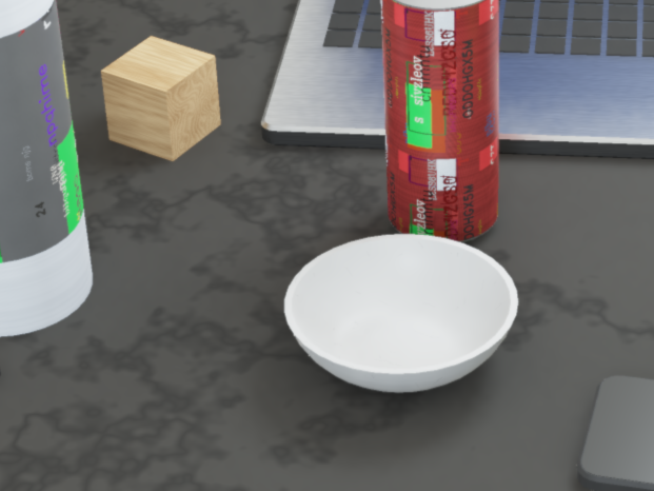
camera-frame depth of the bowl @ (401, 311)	94 centimeters
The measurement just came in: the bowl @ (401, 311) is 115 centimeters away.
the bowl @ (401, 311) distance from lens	115 centimeters
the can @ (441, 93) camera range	114 centimeters
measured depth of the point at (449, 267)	115 centimeters
